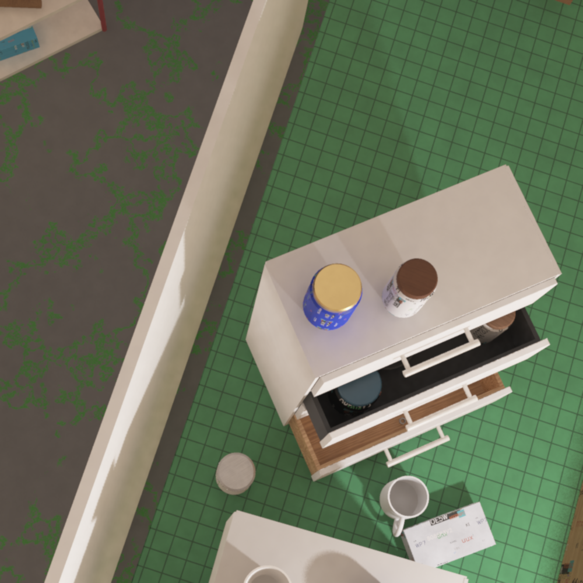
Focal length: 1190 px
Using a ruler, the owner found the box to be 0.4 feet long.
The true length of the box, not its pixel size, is 0.4 feet.
